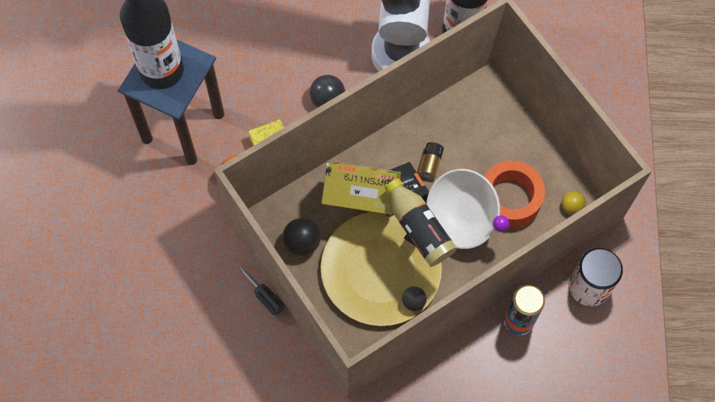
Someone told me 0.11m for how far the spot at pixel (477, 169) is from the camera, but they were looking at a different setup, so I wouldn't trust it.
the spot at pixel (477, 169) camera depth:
2.22m.
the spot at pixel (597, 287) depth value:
2.03m.
